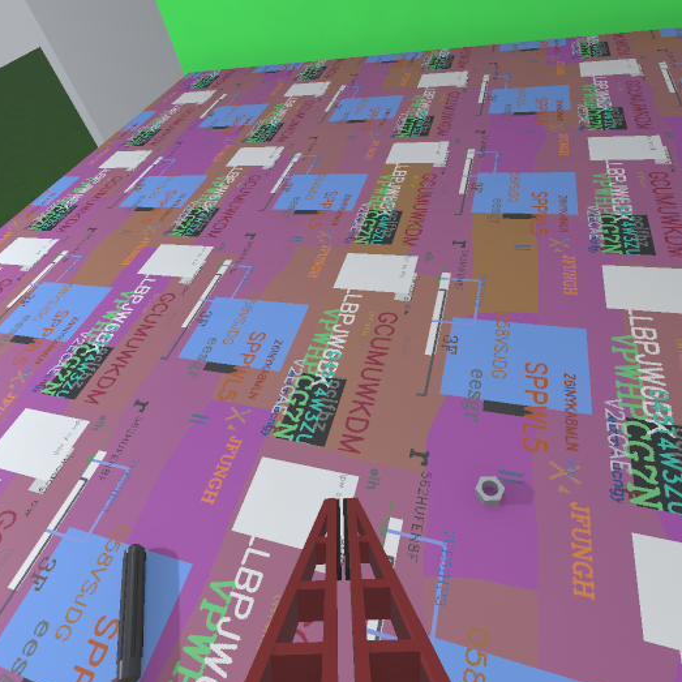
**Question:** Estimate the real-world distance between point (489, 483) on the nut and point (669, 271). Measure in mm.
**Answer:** I get 213 mm.

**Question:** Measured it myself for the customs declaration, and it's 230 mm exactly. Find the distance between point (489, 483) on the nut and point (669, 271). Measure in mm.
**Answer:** It's 230 mm.

